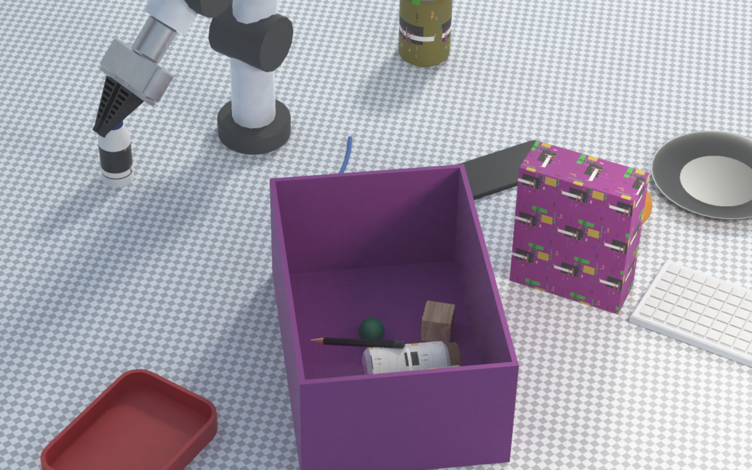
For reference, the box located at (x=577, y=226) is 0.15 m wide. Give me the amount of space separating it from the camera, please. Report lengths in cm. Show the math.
Real size ≈ 15.0 cm (given)
Edges: (515, 209), (638, 245)
Apparent size = sqrt((638 - 515)^2 + (245 - 209)^2) = 128 px
Focal length ≈ 1850 px
Distance from the camera = focal length * real size / apparent size = 1850 * 15.0 / 128 = 216.8 cm
